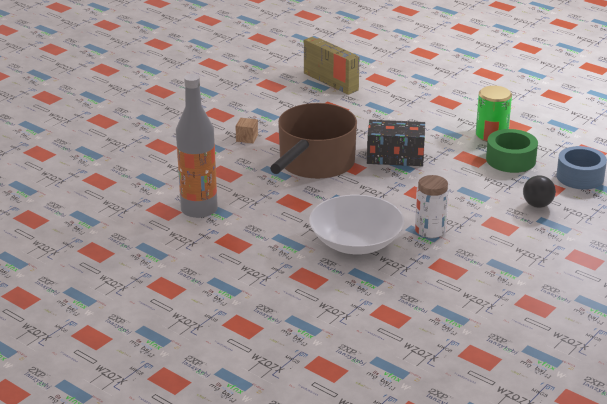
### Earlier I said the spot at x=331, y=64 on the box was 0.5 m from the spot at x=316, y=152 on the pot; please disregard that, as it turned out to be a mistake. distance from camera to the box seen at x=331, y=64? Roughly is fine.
Approximately 3.1 m.

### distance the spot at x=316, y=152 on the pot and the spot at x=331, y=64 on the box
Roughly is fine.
It comes to 0.4 m.

